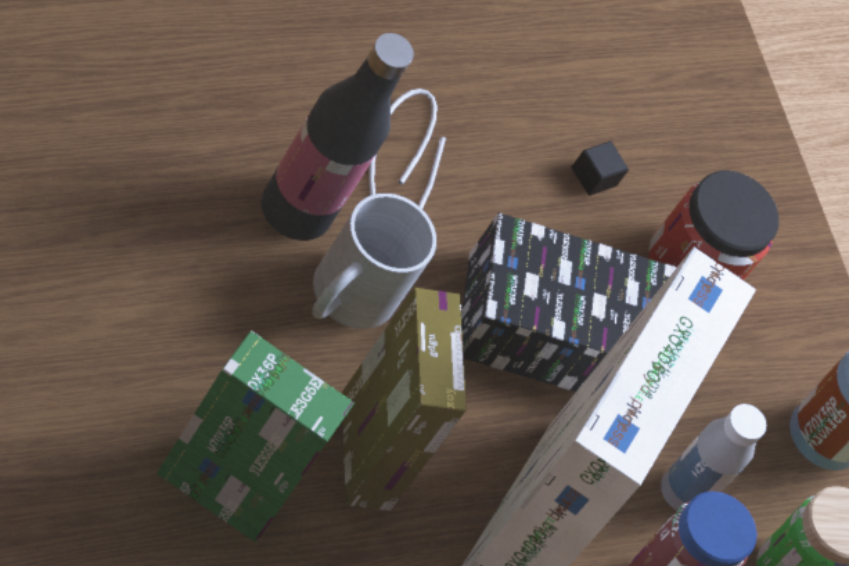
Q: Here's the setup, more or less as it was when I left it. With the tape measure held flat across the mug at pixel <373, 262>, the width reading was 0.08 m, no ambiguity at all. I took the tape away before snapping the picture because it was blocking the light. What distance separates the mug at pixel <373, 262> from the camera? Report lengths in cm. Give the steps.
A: Actual size = 8.0 cm (as stated)
Endpoints: (335, 240), (409, 289)
Apparent size = sqrt((409 - 335)**2 + (289 - 240)**2) = 89 px
Focal length ~ 3550 px
Depth = focal length * actual size / apparent size = 3550 * 8.0 / 89 = 319.1 cm
